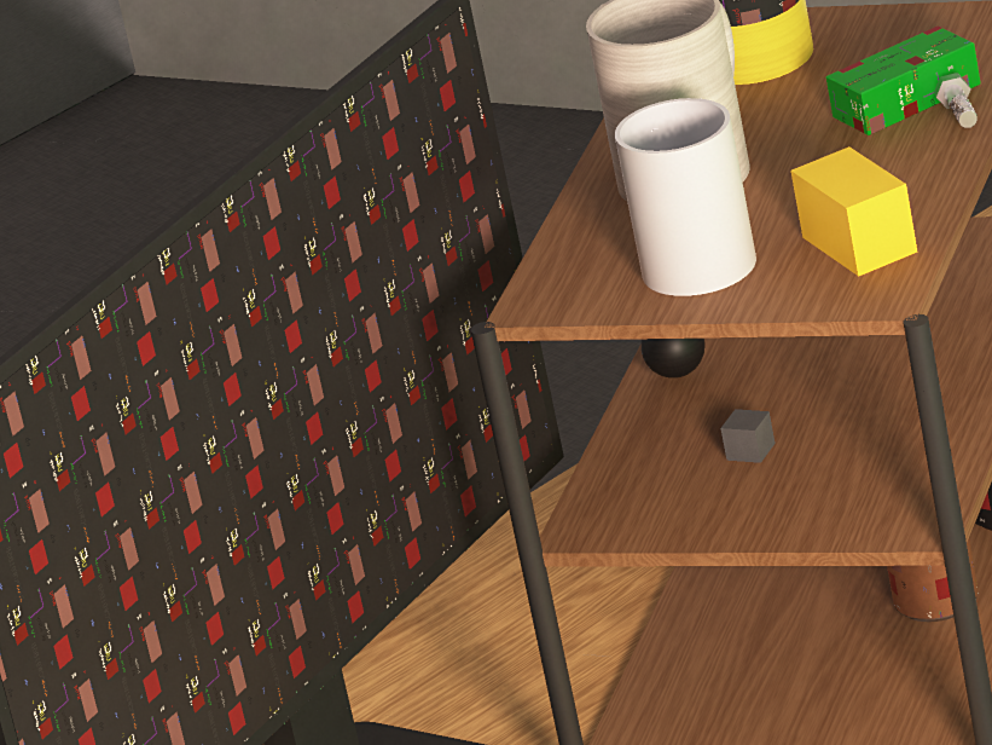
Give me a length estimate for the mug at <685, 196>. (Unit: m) 0.12 m
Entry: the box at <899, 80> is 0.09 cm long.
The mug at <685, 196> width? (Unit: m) 0.07 m
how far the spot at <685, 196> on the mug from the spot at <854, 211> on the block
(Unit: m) 0.1 m
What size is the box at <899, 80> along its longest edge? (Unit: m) That 0.09 cm doesn't fit this picture. I'd estimate 0.09 m.
